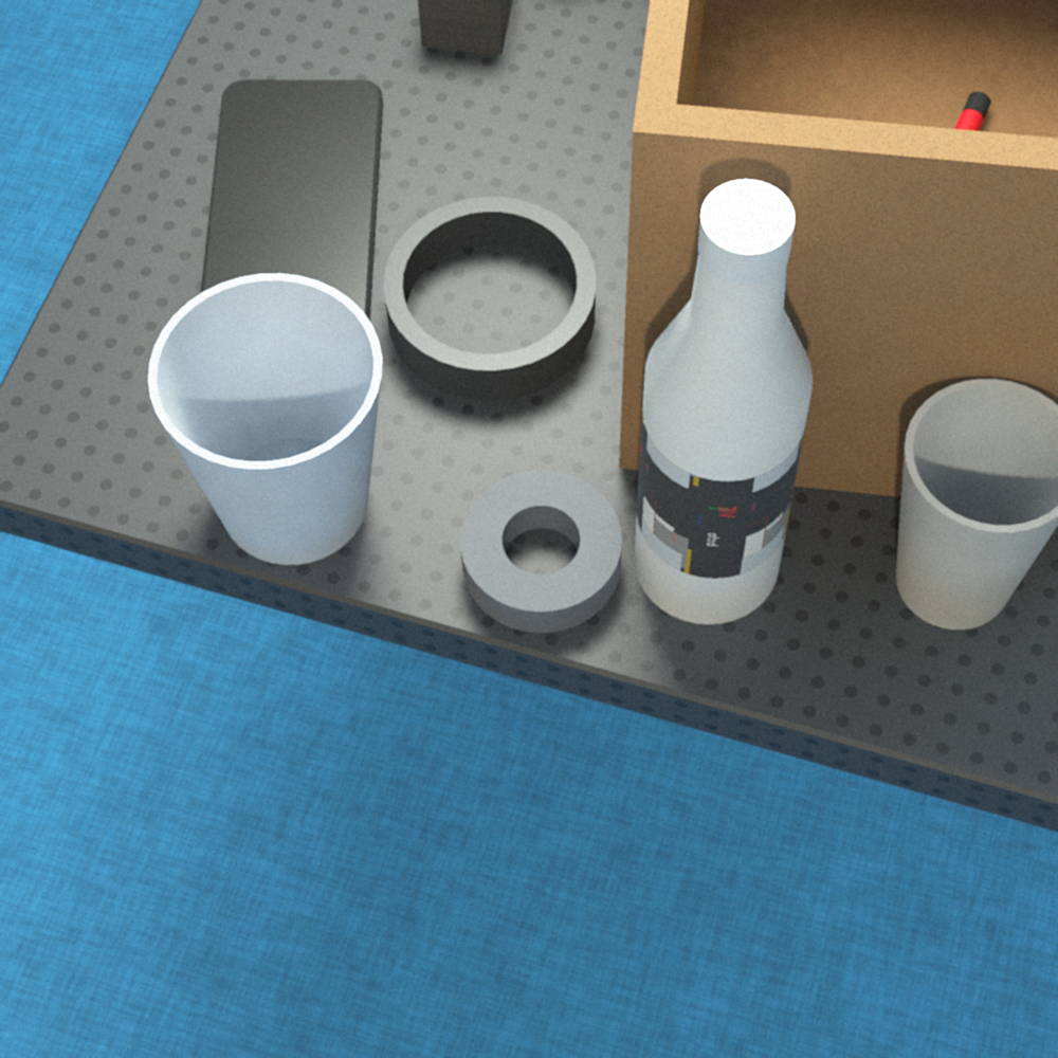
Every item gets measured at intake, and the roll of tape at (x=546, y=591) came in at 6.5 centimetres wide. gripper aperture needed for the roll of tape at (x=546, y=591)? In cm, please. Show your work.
Physical span ≈ 6.5 cm (your figure)
Answer: 6.5 cm
